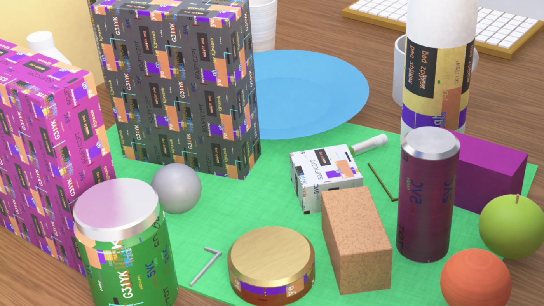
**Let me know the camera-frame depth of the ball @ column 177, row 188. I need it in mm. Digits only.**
761

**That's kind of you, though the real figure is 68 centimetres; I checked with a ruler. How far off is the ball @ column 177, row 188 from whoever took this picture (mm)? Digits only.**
680

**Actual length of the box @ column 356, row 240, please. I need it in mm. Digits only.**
98

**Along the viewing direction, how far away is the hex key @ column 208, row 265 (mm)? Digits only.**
644

